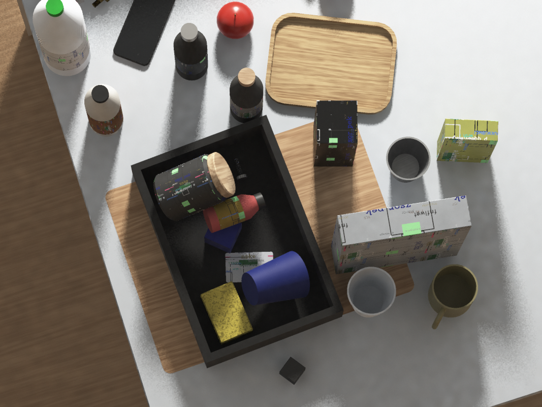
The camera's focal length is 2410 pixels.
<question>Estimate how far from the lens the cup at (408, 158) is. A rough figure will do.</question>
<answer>14 feet</answer>
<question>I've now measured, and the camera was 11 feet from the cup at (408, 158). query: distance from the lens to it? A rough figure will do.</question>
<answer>11 feet</answer>
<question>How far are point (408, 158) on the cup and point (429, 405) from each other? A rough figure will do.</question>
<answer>1 foot</answer>
